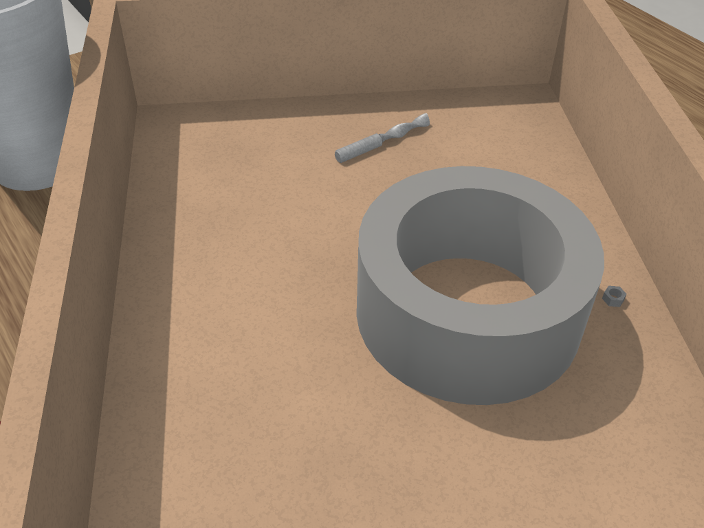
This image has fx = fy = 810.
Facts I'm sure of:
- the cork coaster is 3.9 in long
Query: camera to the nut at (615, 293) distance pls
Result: 16.1 in
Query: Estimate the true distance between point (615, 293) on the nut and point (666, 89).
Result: 4.2 in
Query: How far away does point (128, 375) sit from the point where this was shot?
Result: 14.6 in
